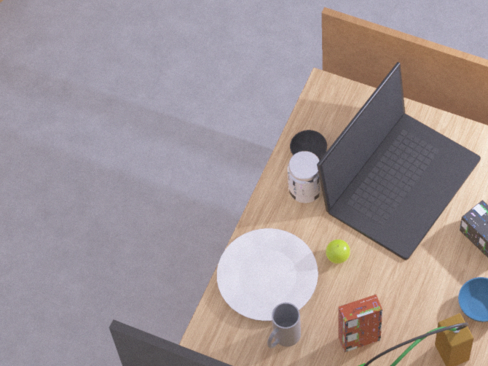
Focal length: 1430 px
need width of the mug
7 centimetres
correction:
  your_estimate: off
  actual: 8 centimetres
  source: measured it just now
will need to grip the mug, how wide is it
8 centimetres
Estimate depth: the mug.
423 centimetres
